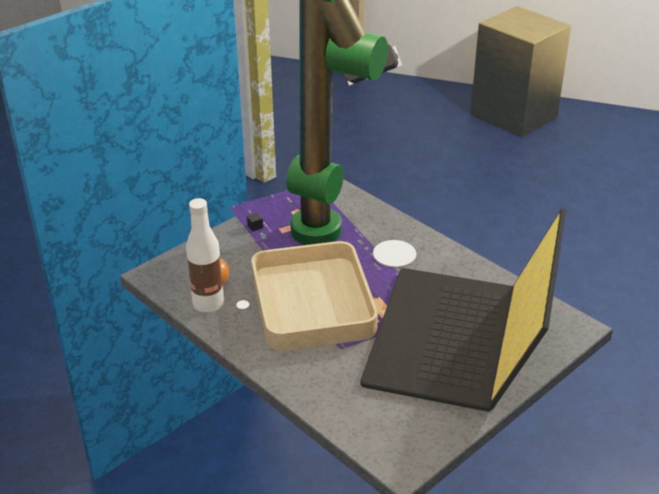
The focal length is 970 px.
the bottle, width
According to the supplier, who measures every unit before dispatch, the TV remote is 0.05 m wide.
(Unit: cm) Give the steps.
Depth ~ 177.8 cm
Opposite edges: (187, 257), (219, 254)
Apparent size = sqrt((219 - 187)**2 + (257 - 254)**2) = 32 px
True size = depth * apparent size / focal length = 177.8 * 32 / 970 = 5.9 cm
